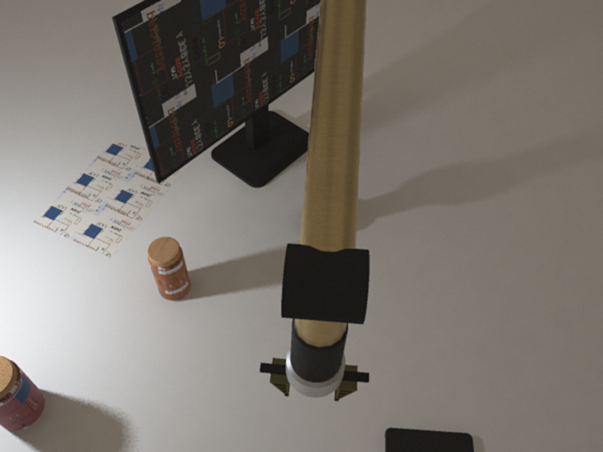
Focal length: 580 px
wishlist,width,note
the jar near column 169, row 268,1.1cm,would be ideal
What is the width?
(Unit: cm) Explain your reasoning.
Distance: about 107.7 cm
Edges: (153, 273), (185, 263)
Size in the image = sqrt((185 - 153)^2 + (273 - 263)^2) = 34 px
Physical size = distance * size in the image / focal length = 107.7 * 34 / 580 = 6.3 cm
